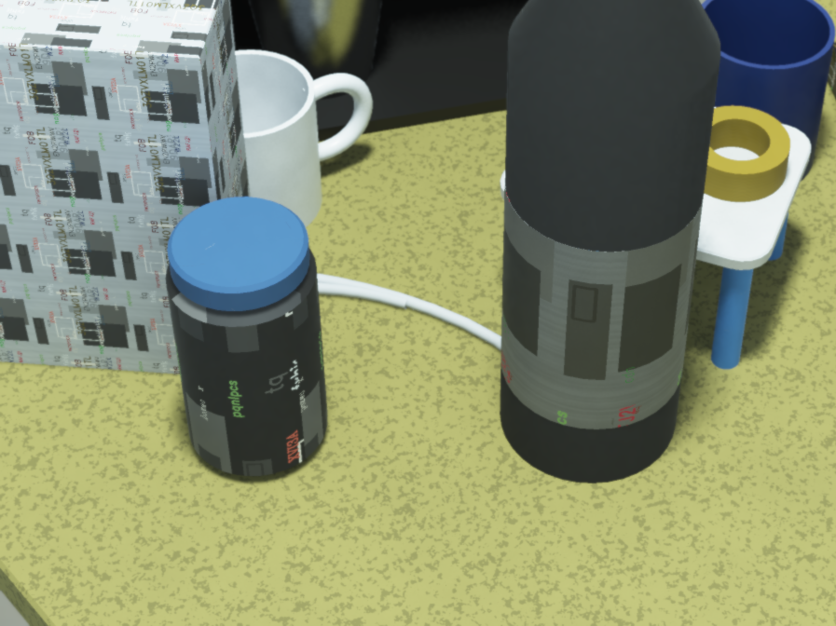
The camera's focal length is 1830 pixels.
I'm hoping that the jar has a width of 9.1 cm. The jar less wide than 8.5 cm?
Yes.
